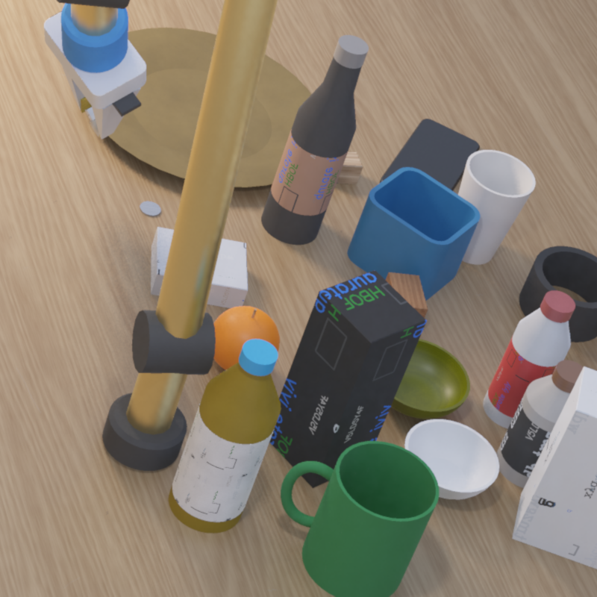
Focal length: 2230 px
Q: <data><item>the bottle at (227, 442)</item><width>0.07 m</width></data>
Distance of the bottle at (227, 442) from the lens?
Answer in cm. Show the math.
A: Physical size ≈ 7.0 cm (as stated)
Edge pixels: (193, 422), (266, 448)
Size in the image = √((266 − 193)² + (448 − 422)²) = 77 px
Depth = focal length × physical size ÷ size in the image = 2230 × 7.0 ÷ 77 = 202.7 cm
